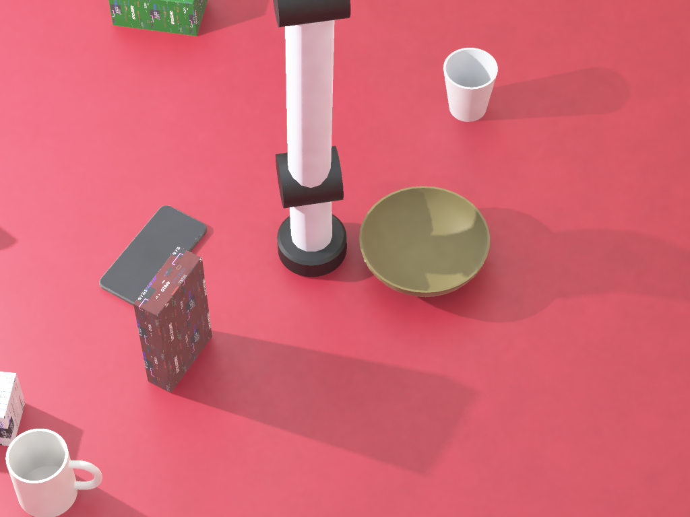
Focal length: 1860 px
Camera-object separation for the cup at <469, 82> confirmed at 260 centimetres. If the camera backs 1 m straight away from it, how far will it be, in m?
It works out to 3.6 m.
